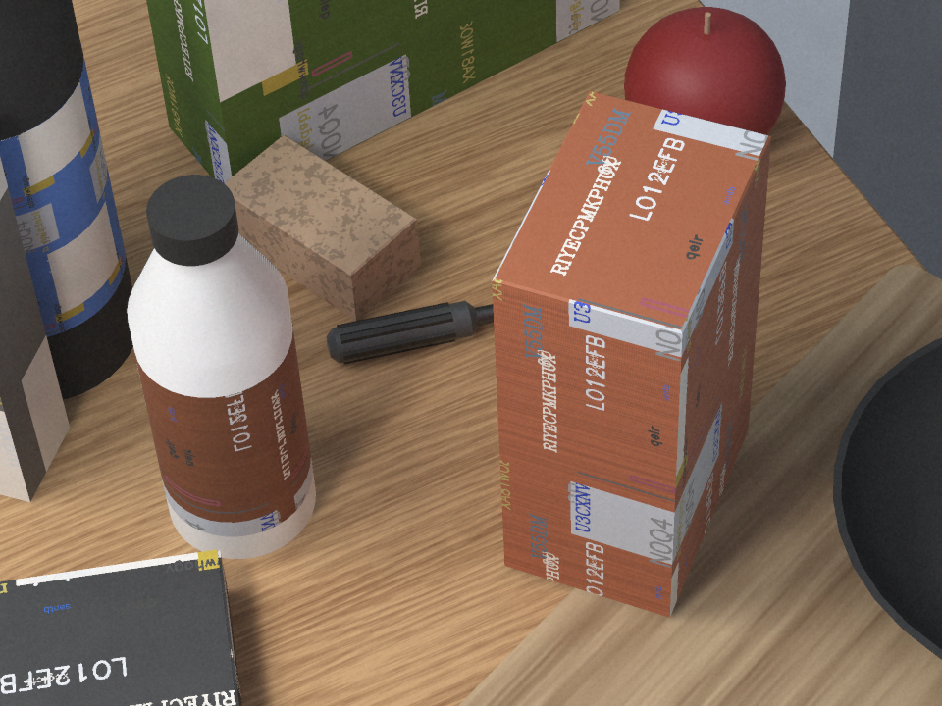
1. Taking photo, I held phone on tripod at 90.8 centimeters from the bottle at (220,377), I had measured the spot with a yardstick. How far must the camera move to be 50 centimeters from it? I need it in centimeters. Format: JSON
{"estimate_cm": 40.8}
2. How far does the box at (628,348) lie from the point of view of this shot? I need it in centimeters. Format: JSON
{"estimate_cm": 84.8}
